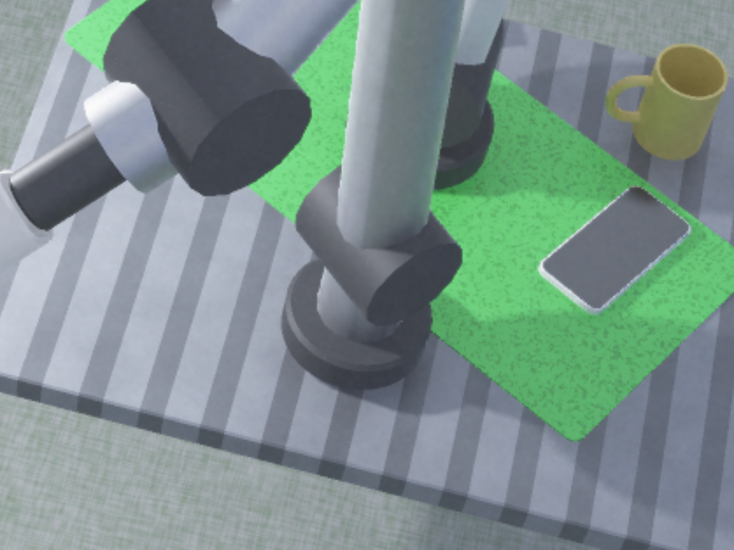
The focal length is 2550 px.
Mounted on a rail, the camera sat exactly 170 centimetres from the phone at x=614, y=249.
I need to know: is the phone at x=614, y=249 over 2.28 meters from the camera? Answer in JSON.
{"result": false}
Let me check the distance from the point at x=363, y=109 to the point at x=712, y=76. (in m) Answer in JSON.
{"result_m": 0.41}
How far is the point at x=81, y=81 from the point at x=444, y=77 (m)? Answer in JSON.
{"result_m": 0.41}
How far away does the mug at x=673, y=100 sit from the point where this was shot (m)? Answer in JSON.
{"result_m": 1.72}
